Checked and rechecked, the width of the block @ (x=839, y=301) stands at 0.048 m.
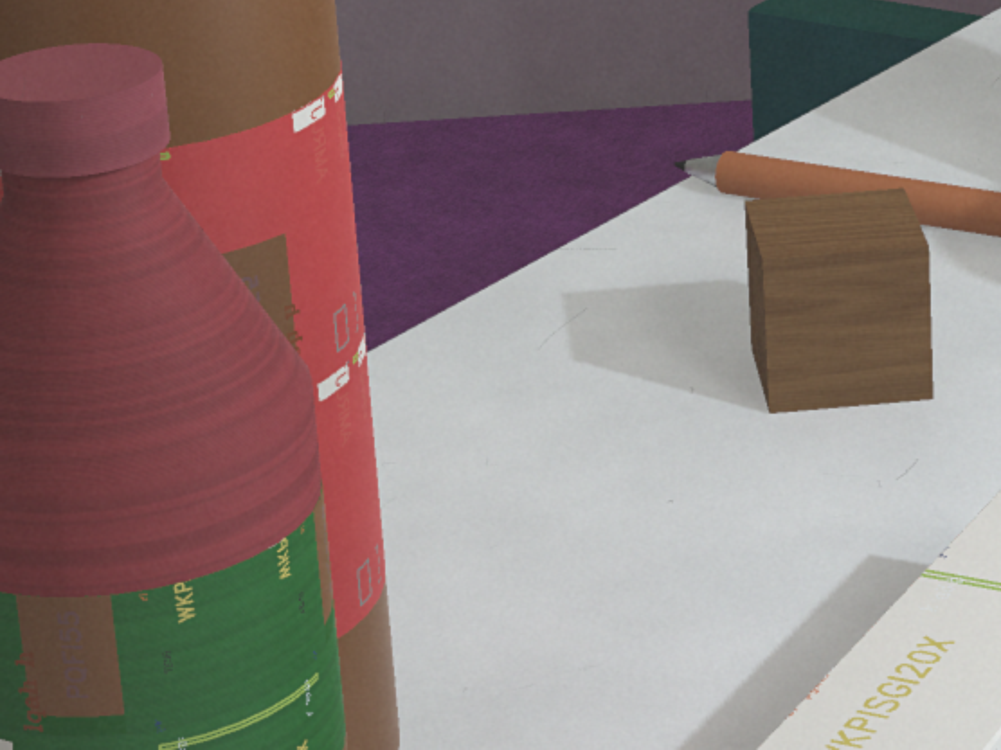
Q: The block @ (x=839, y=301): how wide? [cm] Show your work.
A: Actual size = 4.8 cm (from the question)
So the width is 4.8 cm.
